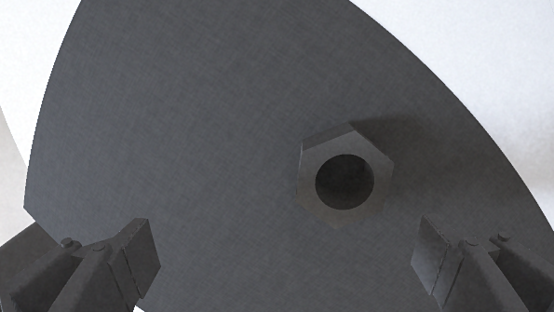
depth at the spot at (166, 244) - 15.5 cm
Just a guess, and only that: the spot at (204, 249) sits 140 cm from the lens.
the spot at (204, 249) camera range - 15.3 cm
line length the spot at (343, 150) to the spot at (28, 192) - 23 cm
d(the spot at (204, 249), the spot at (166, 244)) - 2.5 cm
